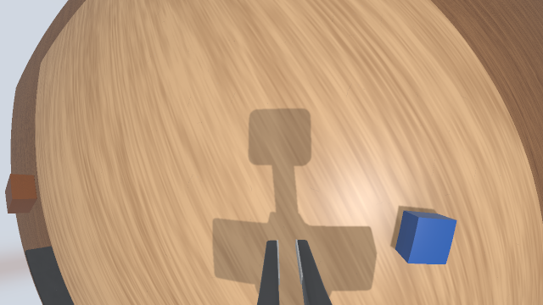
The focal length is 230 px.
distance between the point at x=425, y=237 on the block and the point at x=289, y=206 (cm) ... 10.1
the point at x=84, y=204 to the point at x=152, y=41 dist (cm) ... 23.5
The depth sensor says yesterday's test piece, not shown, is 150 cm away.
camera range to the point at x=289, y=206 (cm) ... 16.9
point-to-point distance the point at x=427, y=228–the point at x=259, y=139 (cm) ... 13.9
